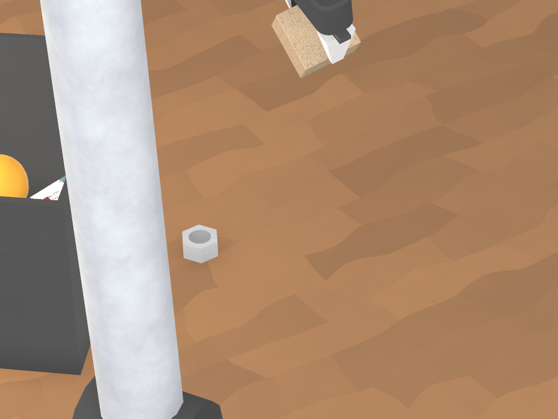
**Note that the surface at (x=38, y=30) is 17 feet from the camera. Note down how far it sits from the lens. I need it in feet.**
17 feet

